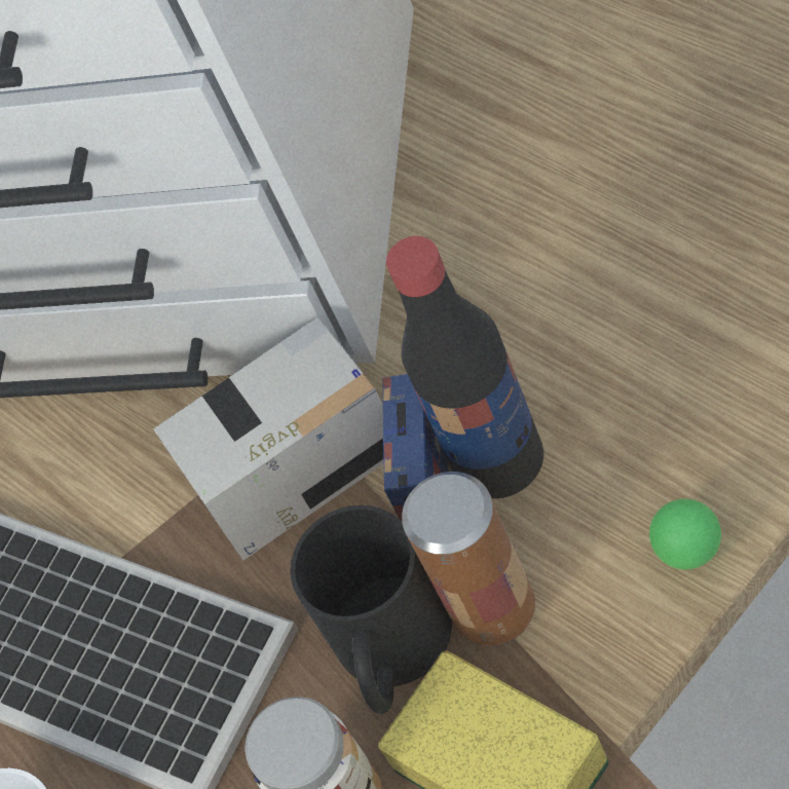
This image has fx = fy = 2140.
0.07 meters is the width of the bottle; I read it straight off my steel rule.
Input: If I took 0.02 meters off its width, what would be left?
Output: 0.05 meters.
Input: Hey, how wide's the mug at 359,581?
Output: 0.09 meters.
